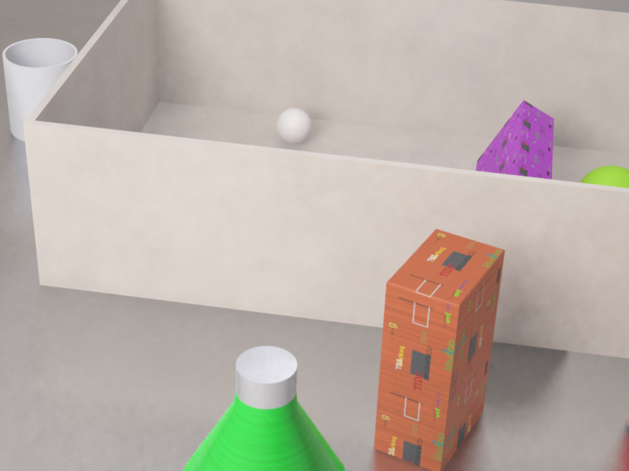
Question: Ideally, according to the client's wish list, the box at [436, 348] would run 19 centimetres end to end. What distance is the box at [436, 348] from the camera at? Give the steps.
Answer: Actual size ≈ 18.7 cm
Opposite edges: (418, 465), (450, 233)
Size in pixels = √((450 − 418)² + (465 − 233)²) = 234 px
Focal length ≈ 1300 px
Distance = focal length × actual size ÷ size in pixels = 1300 × 18.7 ÷ 234 = 103.9 cm
